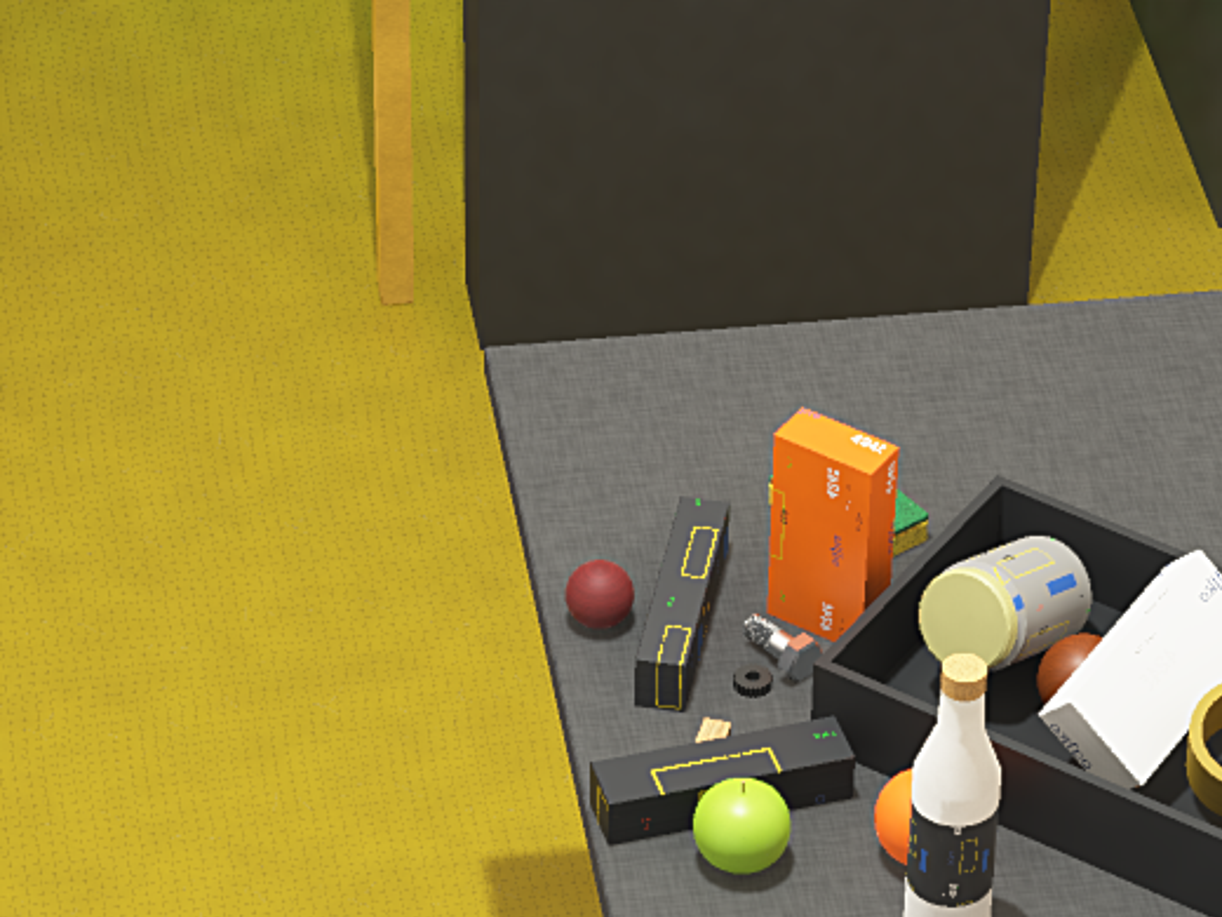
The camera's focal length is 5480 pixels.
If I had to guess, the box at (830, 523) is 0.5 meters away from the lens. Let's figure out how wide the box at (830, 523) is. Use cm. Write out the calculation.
Distance ≈ 397.8 cm
Opposite edges: (773, 522), (895, 527)
Size in pixels = sqrt((895 - 773)^2 + (527 - 522)^2) = 122 px
Actual size = distance * size in pixels / focal length = 397.8 * 122 / 5480 = 8.9 cm
